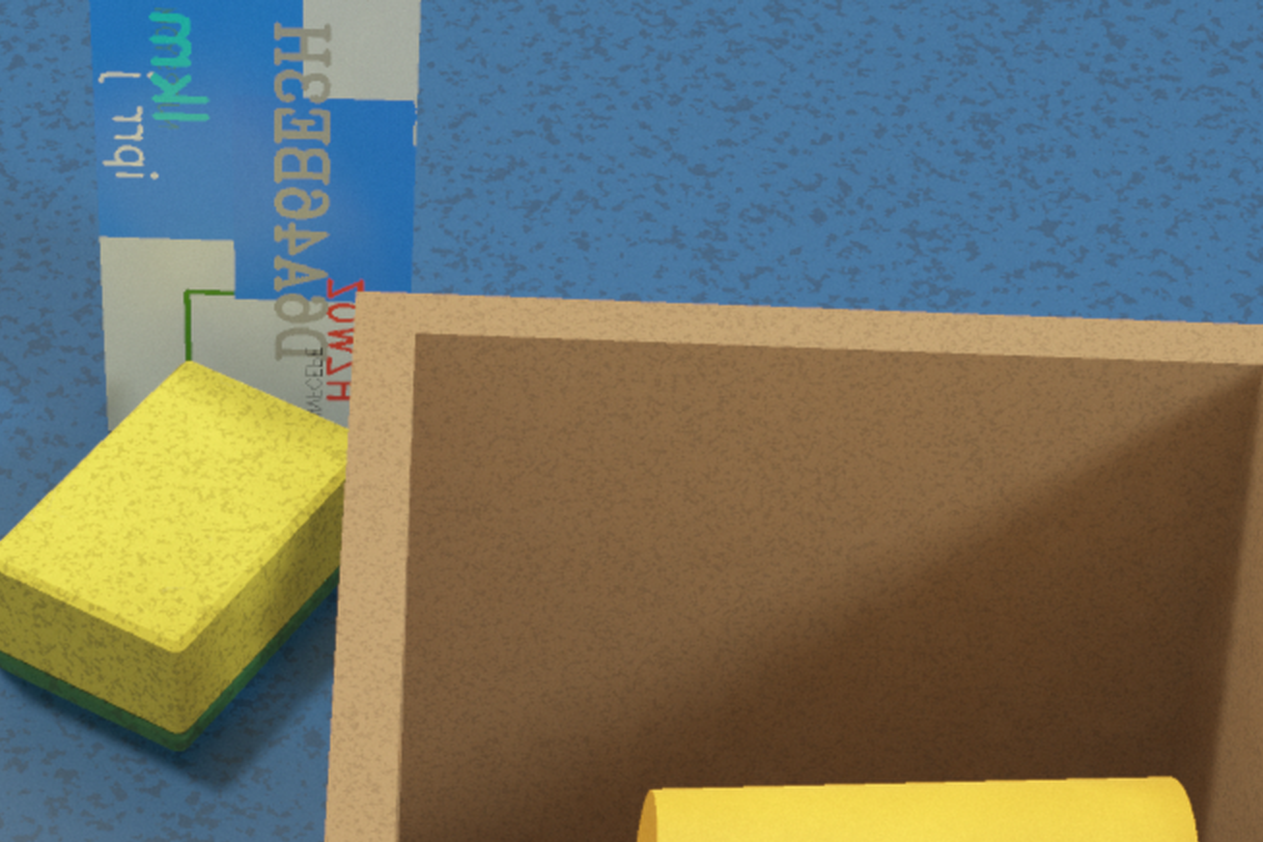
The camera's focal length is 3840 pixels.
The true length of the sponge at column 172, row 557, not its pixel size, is 10.3 cm.
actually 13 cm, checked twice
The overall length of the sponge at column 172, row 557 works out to 13 cm.
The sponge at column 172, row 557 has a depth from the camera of 125.8 cm.
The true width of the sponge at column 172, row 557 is 9 cm.
